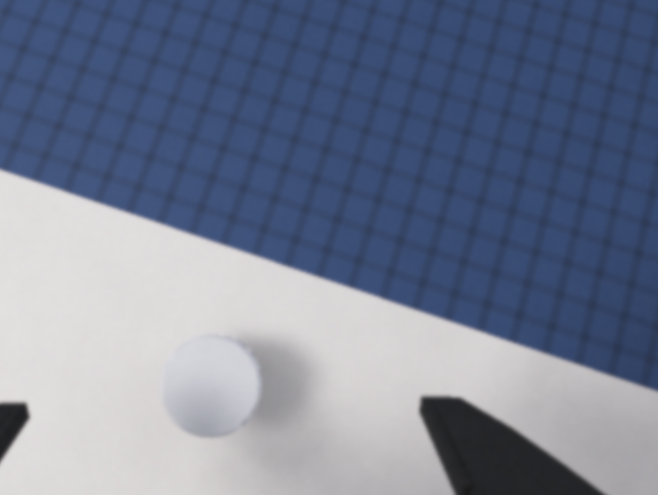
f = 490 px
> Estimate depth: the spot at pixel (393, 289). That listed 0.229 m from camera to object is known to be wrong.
About 0.191 m.
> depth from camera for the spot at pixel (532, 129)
About 0.213 m.
